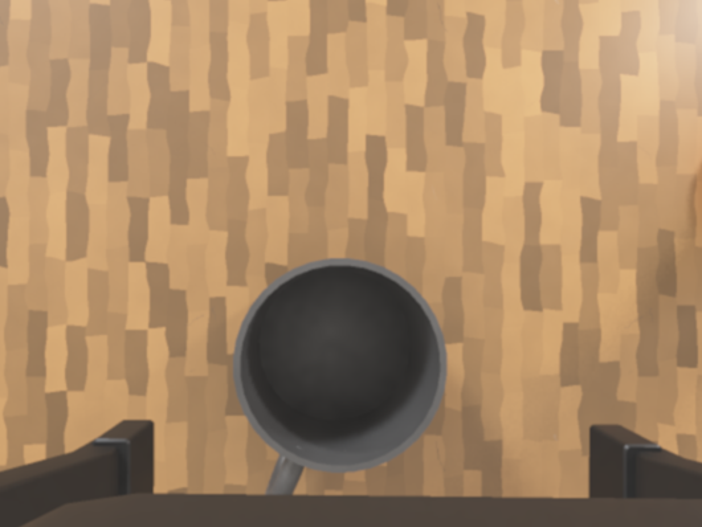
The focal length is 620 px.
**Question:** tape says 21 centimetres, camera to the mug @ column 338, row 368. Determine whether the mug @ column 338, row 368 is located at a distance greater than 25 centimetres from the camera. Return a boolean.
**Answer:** false

